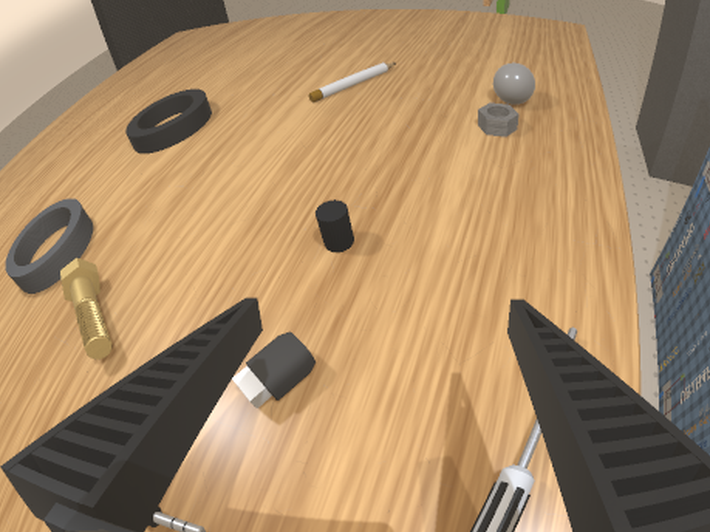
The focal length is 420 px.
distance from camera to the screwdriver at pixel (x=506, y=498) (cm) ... 14.7
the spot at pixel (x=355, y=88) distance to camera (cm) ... 44.2
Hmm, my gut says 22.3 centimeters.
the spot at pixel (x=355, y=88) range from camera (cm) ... 44.2
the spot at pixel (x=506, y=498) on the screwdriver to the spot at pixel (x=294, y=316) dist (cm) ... 15.6
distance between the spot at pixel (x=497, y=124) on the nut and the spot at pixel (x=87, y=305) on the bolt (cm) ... 35.4
